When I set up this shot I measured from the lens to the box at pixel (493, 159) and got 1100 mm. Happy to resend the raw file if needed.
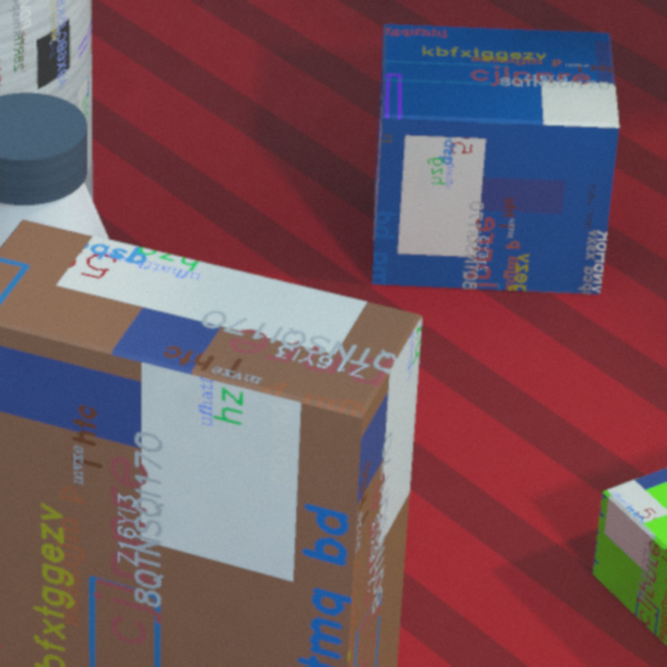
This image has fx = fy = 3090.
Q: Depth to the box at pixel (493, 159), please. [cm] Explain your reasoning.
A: Distance ≈ 110.0 cm (given)
Answer: 110.0 cm
